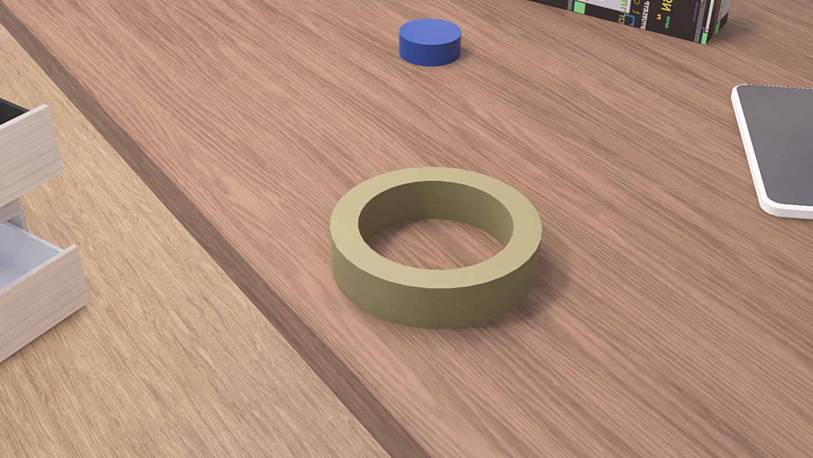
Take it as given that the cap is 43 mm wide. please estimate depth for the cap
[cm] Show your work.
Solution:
True size ~ 4.3 cm (given)
Edge pixels: (399, 42), (460, 42)
Size in pixels = 460 - 399 = 61 px
Focal length ~ 1030 px
Depth = focal length * true size / size in pixels = 1030 * 4.3 / 61 = 72.6 cm
